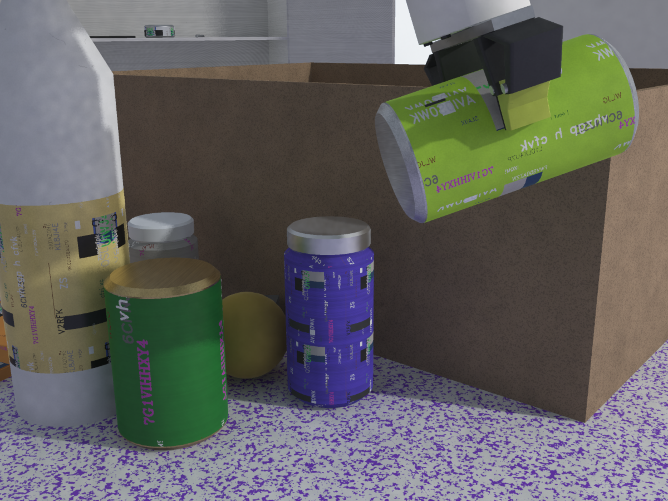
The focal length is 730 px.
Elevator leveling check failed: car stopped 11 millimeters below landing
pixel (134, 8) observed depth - 2264 millimeters
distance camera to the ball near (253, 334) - 537 millimeters
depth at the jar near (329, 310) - 497 millimeters
